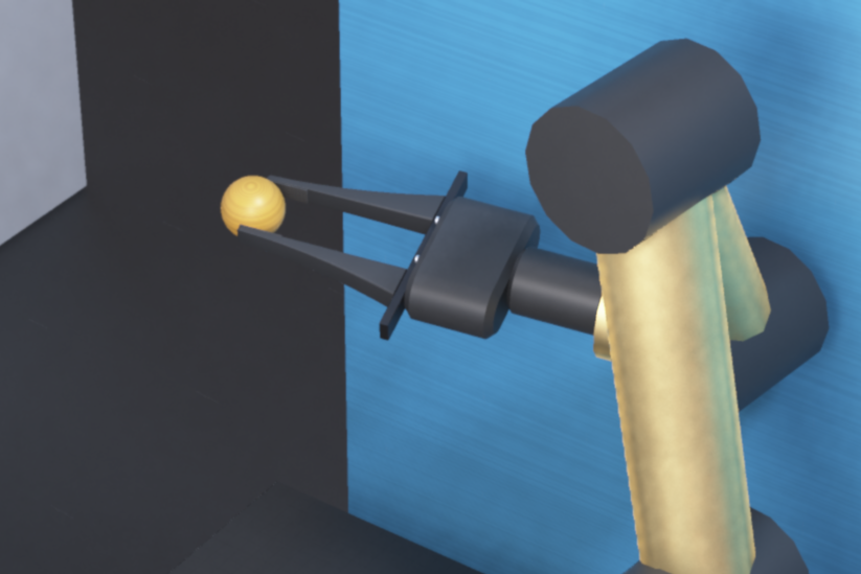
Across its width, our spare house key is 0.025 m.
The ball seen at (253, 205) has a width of 0.04 m.
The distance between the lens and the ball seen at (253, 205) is 1.81 m.
